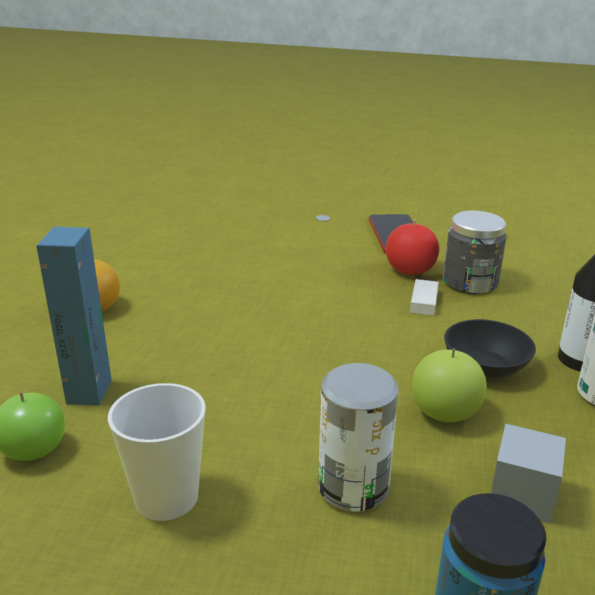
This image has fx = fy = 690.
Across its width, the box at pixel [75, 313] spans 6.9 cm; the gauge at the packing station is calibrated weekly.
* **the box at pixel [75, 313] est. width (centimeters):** 6.9
